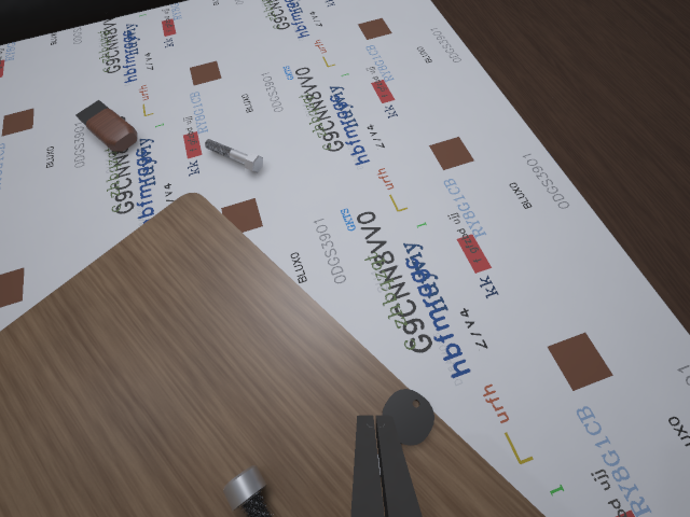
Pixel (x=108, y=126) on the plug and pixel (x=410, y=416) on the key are 31 cm apart.
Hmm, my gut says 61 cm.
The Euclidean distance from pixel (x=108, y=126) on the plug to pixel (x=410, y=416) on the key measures 31 cm.
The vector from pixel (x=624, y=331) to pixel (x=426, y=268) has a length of 12 cm.
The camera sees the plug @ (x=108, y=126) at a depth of 29 cm.
